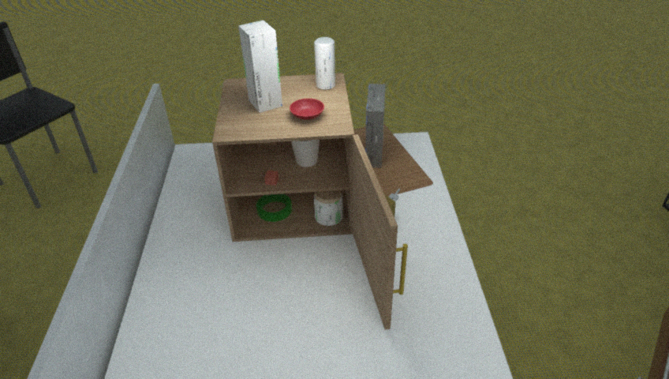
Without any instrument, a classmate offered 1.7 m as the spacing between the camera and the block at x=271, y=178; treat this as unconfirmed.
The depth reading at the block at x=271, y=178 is 1.4 m.
